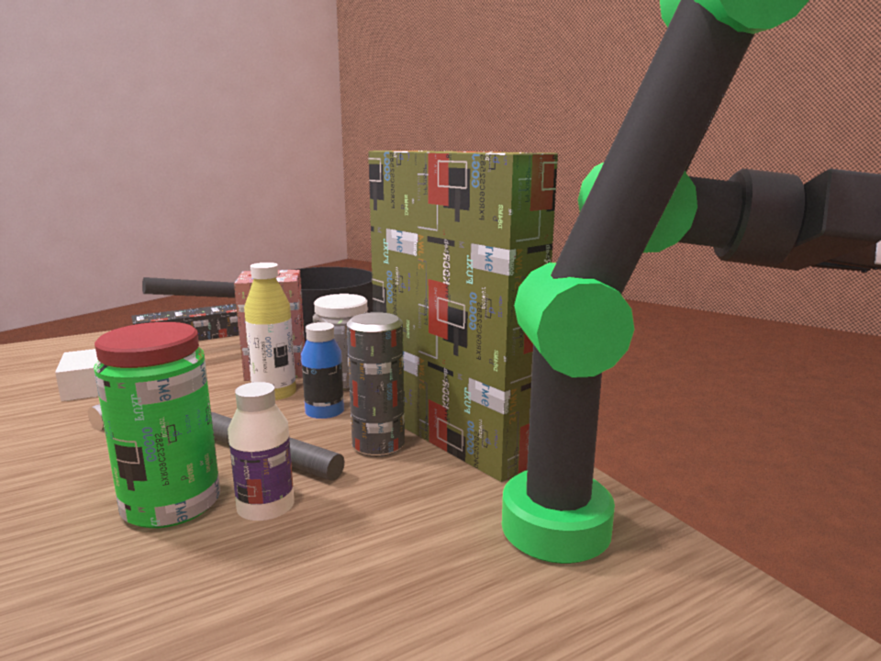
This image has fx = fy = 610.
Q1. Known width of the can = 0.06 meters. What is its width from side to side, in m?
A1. 0.06

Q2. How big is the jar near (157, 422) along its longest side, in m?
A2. 0.19

